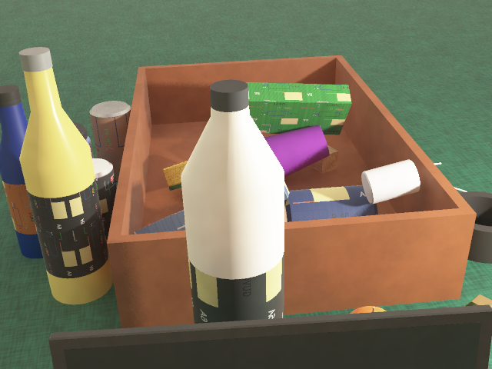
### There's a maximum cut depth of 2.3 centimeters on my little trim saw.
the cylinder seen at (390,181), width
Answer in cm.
roughly 4.2 centimeters

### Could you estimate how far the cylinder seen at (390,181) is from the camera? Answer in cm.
Looks like 71.3 centimeters.

